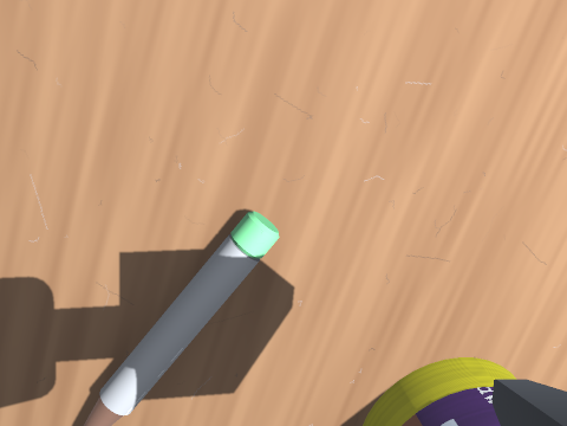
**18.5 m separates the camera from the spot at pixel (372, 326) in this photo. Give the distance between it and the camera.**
That 18.5 m doesn't fit this picture. I'd estimate 18.5 cm.

